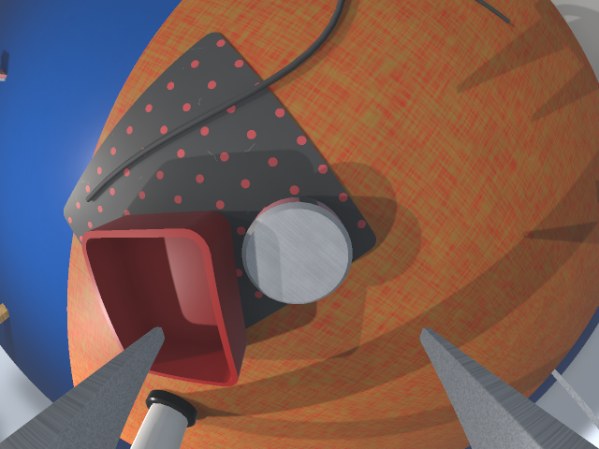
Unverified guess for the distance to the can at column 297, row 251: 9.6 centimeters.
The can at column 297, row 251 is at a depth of 17.8 centimeters.
